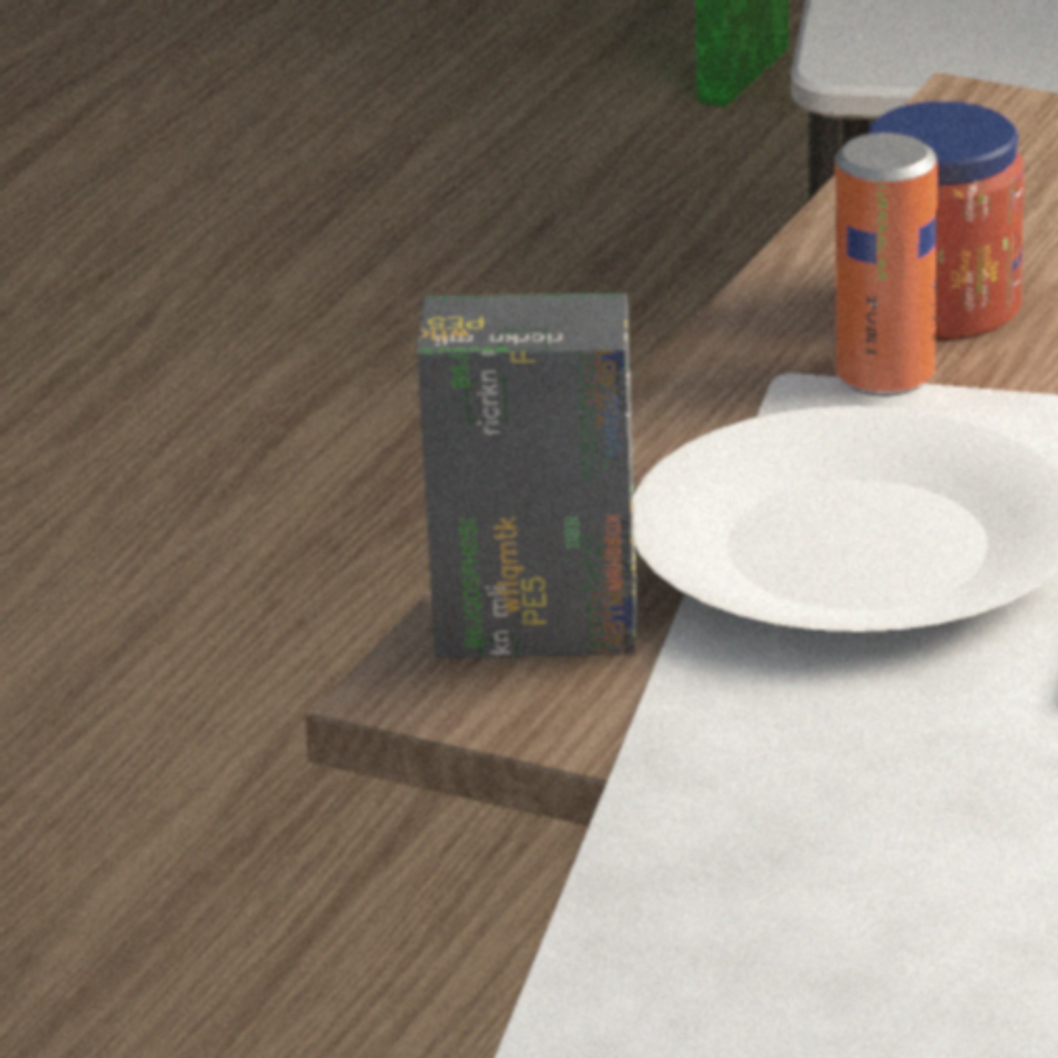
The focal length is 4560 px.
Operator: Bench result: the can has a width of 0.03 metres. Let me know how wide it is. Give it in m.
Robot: 0.03 metres
